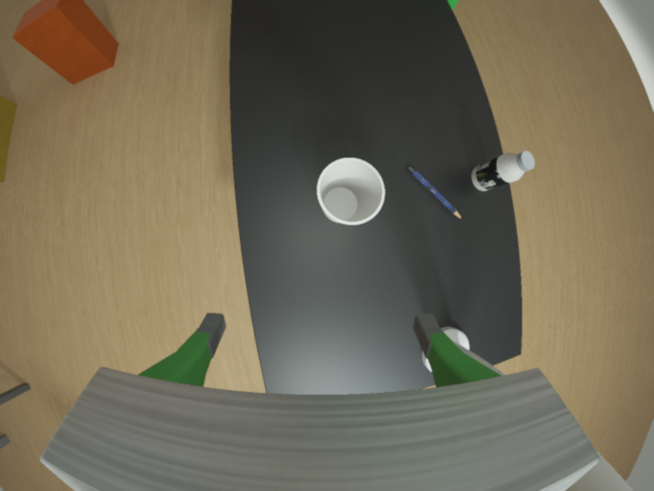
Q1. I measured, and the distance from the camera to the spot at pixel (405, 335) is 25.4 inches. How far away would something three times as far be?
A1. 76.2 inches.

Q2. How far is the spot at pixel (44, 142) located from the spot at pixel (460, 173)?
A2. About 120.5 inches.

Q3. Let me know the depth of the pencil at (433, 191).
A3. About 25.4 inches.

